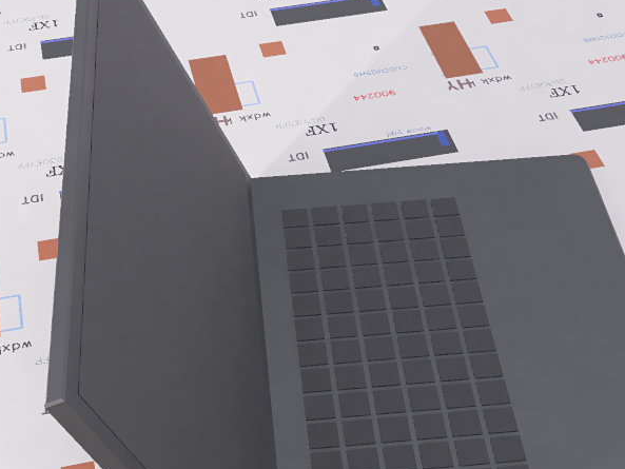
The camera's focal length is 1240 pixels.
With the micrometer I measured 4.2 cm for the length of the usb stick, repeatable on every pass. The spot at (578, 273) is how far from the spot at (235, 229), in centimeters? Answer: 20.6 centimetres
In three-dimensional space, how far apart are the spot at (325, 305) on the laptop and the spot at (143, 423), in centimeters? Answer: 24.8 centimetres
